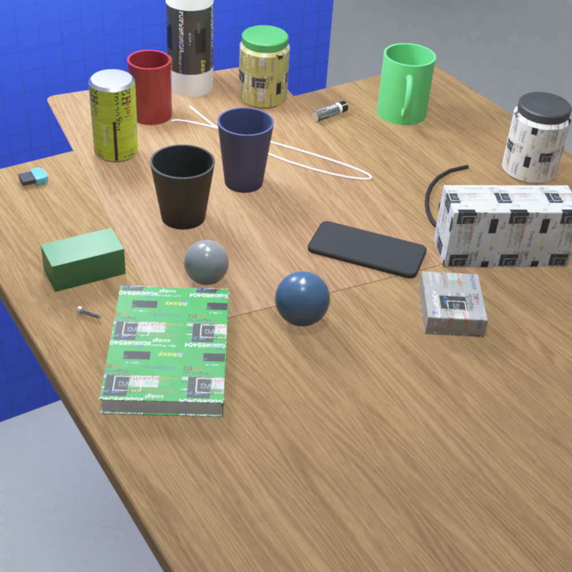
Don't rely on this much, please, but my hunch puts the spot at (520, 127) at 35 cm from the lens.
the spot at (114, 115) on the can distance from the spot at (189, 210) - 20.8 cm
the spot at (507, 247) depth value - 126.9 cm
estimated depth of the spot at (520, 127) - 141 cm
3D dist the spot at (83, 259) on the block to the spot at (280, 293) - 25.1 cm
